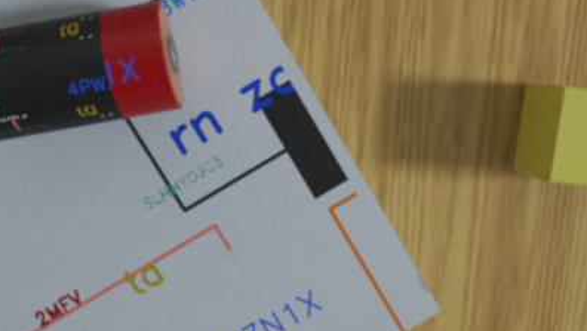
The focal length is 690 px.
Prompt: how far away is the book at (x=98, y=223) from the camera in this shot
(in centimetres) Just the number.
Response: 23.2

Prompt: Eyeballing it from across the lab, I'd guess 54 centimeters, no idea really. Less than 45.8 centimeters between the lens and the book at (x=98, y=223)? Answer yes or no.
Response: yes

